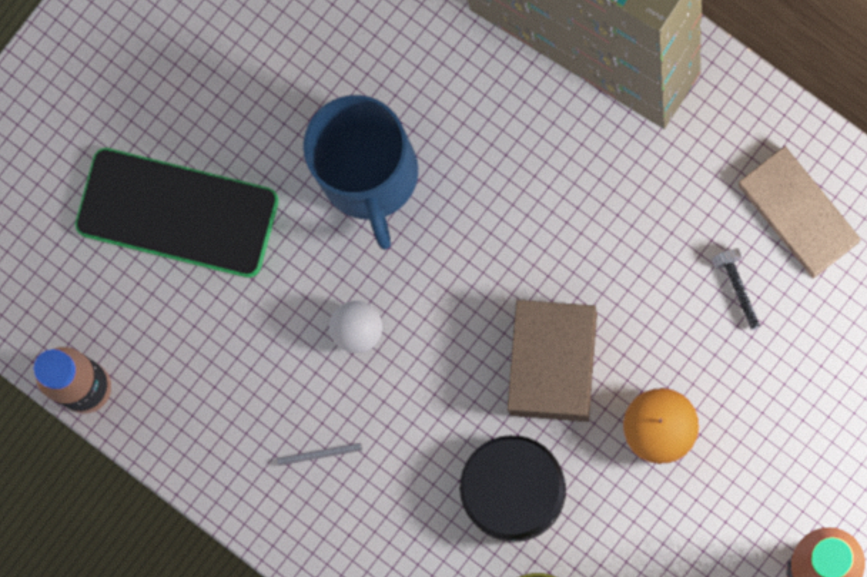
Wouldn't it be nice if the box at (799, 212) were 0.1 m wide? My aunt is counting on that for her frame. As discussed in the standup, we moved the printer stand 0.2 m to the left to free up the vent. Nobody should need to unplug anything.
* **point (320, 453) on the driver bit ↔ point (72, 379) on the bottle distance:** 0.21 m
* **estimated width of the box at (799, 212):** 0.05 m
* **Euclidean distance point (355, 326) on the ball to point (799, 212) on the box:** 0.37 m
